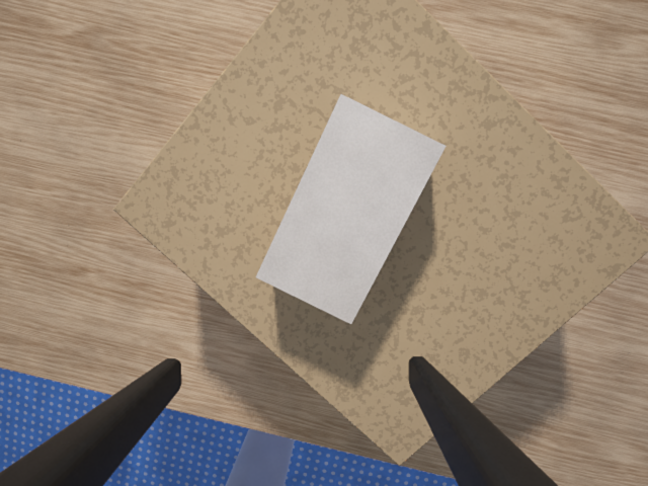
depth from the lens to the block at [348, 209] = 6 in
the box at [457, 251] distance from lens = 7 in
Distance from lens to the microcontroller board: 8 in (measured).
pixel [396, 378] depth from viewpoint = 7 in
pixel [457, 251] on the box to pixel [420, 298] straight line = 1 in
